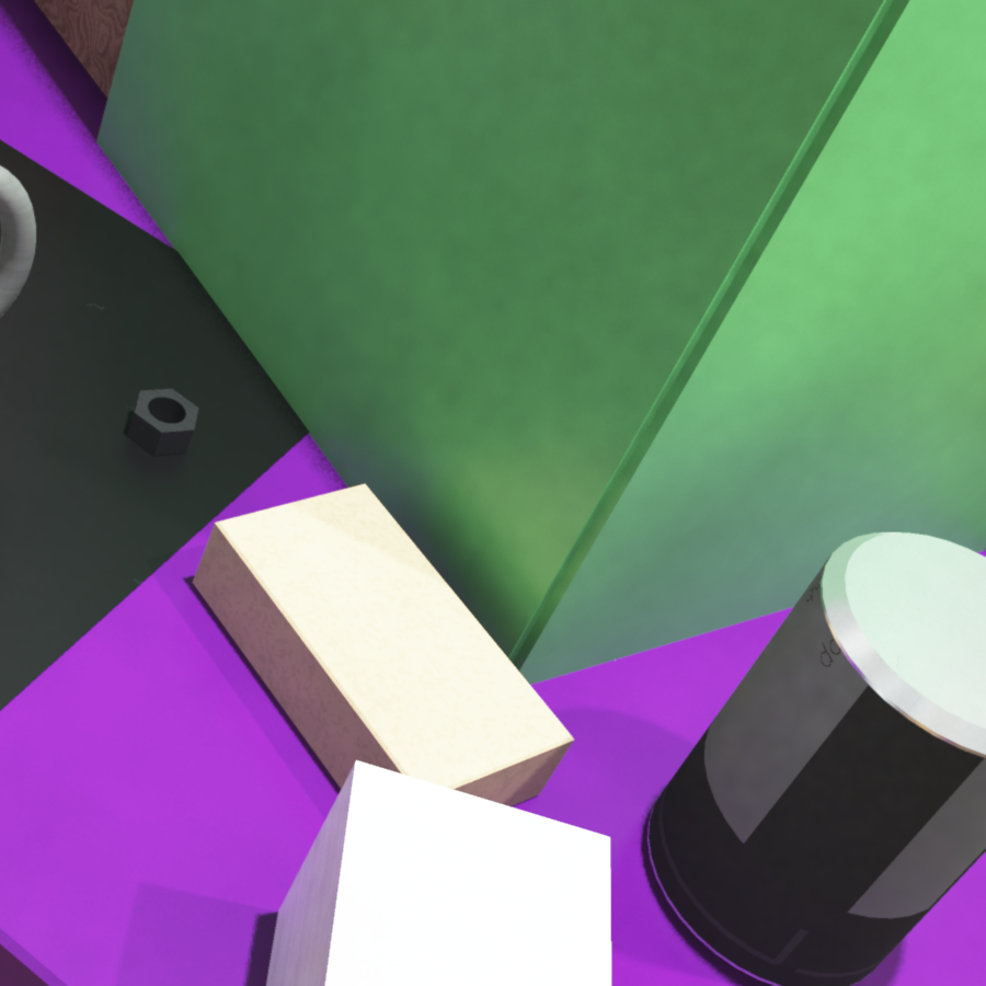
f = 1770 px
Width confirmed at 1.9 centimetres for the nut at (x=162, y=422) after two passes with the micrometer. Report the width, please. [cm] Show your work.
Physical size = 1.9 cm, as given
Answer: 1.9 cm
